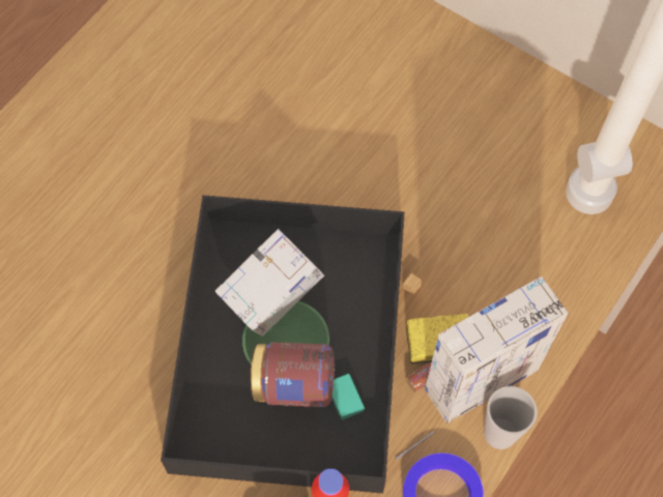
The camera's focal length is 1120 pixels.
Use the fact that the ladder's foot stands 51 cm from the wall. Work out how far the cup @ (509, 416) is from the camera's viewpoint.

The depth of the cup @ (509, 416) is 157 cm.

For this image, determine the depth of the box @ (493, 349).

The camera depth at the box @ (493, 349) is 140 cm.

